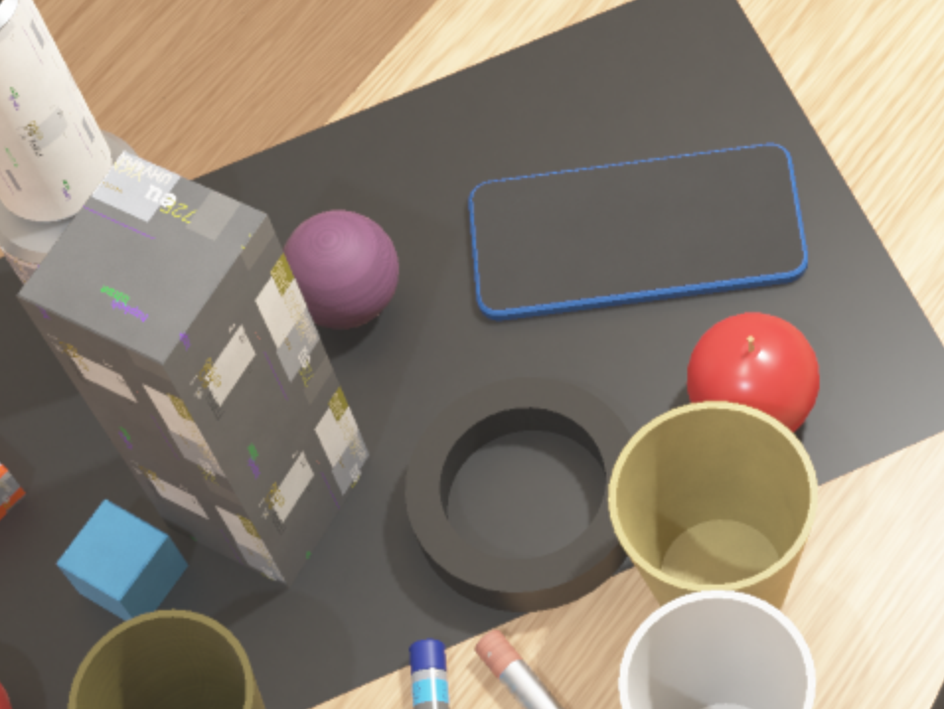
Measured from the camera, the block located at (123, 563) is 96 cm away.
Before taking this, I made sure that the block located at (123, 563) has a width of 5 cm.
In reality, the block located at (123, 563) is 5 cm wide.
